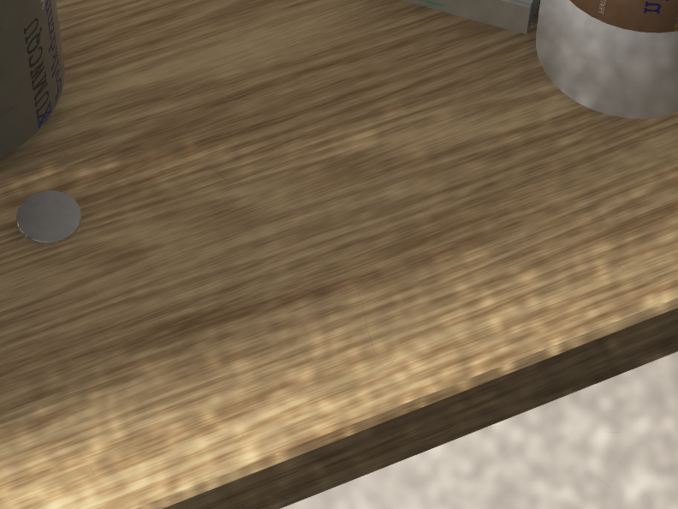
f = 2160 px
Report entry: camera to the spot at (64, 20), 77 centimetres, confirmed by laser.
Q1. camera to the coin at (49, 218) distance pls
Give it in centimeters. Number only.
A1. 71.6

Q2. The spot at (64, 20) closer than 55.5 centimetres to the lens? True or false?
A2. False.

